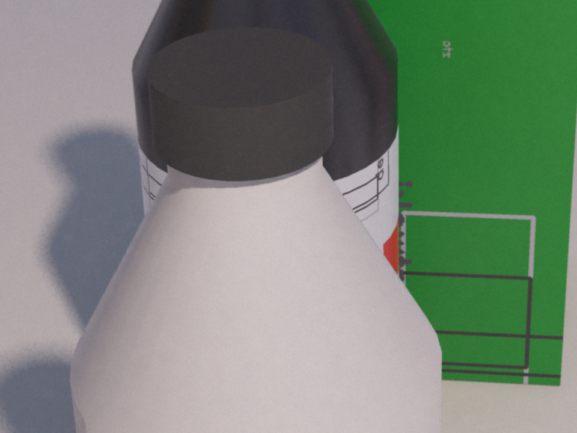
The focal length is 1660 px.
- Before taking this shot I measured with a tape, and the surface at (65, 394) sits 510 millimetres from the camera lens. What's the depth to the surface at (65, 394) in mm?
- 510 millimetres.
